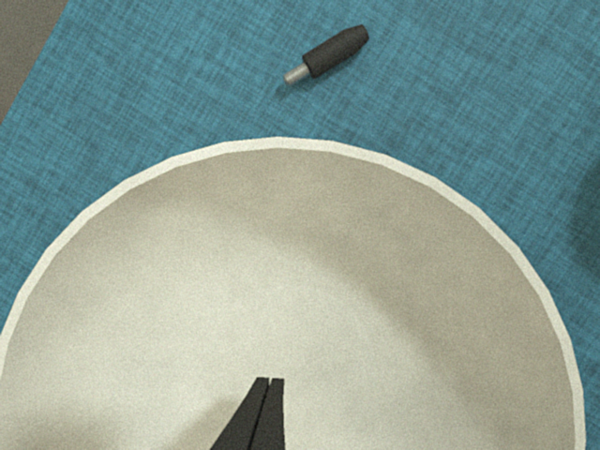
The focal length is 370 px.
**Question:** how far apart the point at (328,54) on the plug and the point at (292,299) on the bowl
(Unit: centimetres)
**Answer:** 10 centimeters.

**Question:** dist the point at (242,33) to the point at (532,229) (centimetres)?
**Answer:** 14.8 centimeters.

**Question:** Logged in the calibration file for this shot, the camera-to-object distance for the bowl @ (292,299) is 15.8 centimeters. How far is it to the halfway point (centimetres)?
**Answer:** 7.9 centimeters.

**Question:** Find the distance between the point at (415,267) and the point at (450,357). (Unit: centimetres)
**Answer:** 3.9 centimeters.

